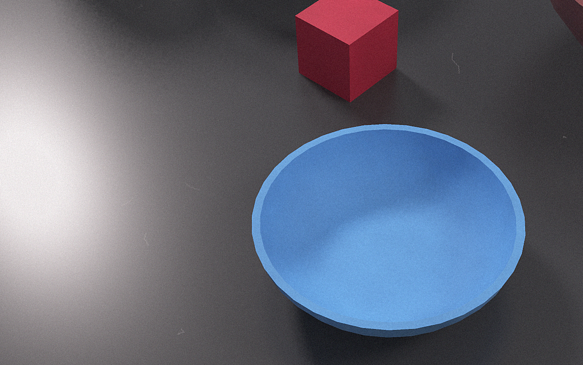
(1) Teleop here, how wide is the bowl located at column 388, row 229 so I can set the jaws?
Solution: 9.4 centimeters
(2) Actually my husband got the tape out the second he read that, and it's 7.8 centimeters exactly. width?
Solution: 7.8 centimeters
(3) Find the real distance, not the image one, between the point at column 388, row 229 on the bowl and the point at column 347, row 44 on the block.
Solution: 7 centimeters
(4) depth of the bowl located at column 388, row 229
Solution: 28 centimeters
